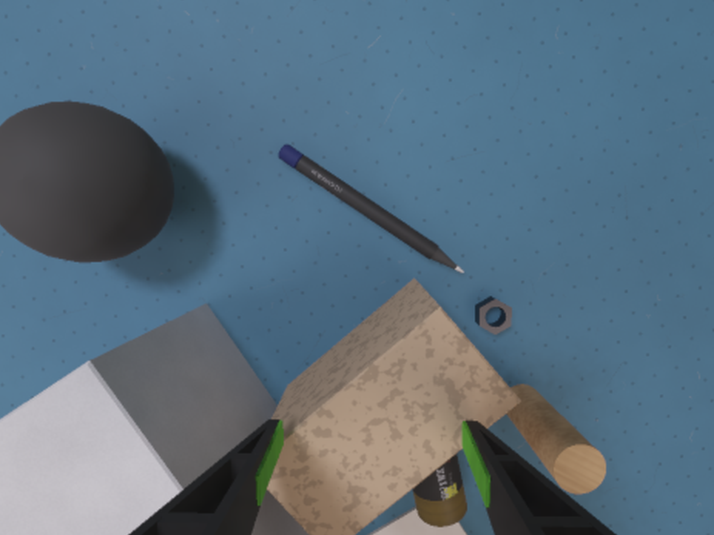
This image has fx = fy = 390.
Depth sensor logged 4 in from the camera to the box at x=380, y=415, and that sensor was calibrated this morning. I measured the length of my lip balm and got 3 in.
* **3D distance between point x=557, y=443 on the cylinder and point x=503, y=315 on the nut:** 1.9 in
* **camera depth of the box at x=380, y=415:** 4 in
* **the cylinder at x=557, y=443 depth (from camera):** 4.6 in
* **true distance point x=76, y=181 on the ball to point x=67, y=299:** 3 in
